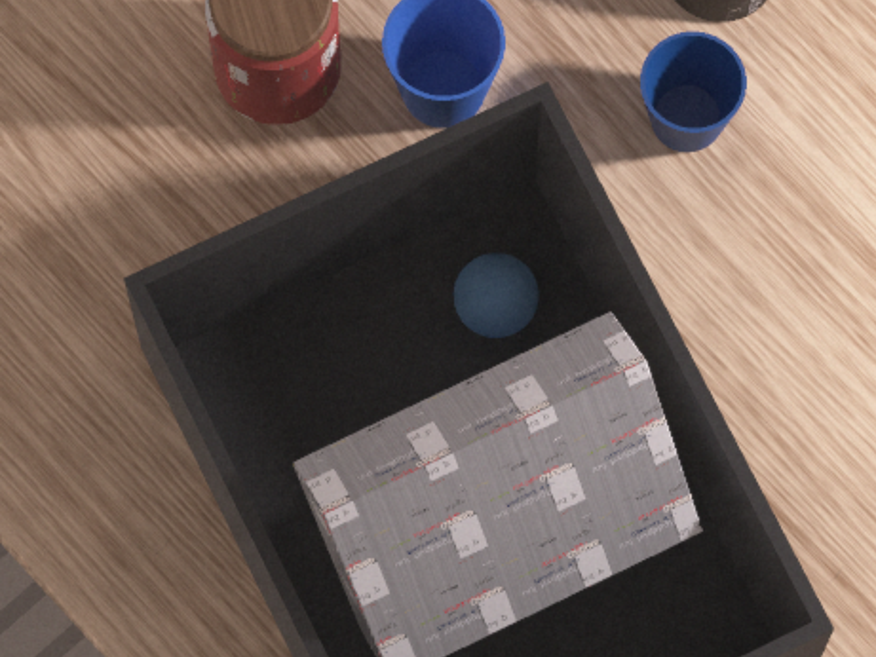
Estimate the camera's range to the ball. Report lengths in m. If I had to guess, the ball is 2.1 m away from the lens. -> 2.86
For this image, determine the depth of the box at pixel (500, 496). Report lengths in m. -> 2.66
